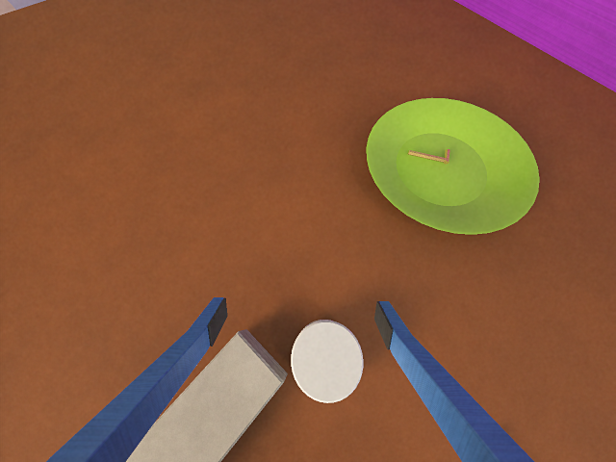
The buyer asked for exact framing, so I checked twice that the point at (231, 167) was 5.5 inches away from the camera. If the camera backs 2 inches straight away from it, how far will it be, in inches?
7.5
